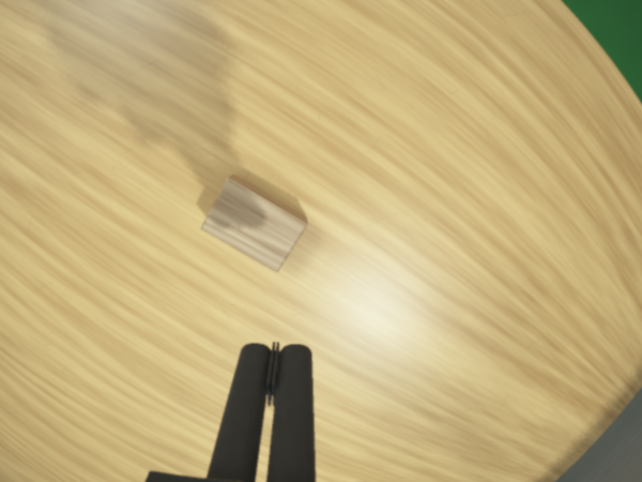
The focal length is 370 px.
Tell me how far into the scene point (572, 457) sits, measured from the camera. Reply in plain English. 311 mm or so.
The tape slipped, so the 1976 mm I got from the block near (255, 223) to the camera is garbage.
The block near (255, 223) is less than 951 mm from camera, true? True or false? true
